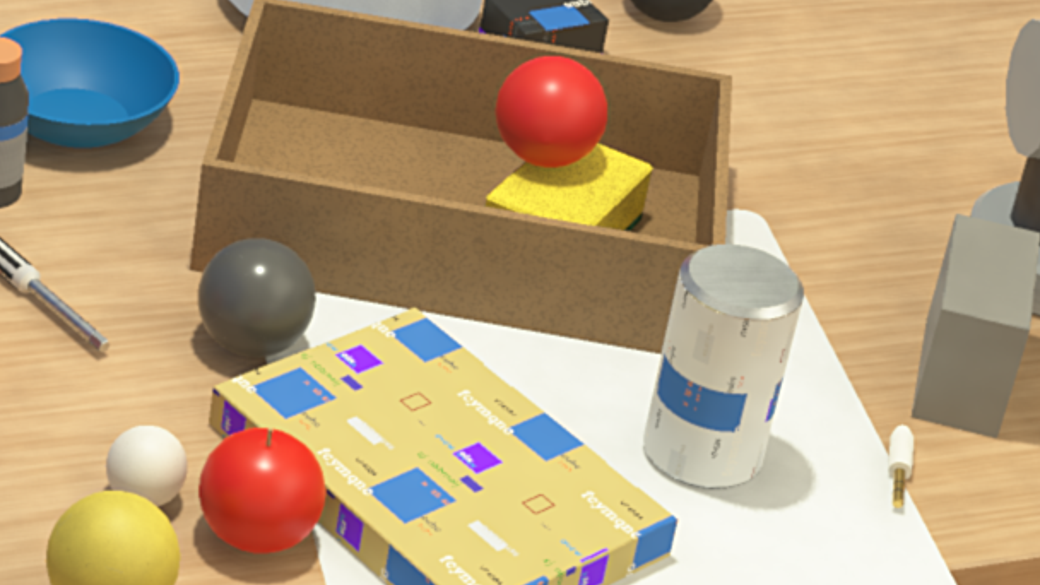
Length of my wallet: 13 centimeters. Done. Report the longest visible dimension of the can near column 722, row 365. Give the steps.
Distance ≈ 161.9 cm
Edges: (691, 485), (751, 246)
Size in pixels = √((751 − 691)² + (485 − 246)²) = 246 px
Focal length ≈ 3010 px
Real size = distance × size in pixels ÷ focal length = 161.9 × 246 ÷ 3010 = 13.2 cm
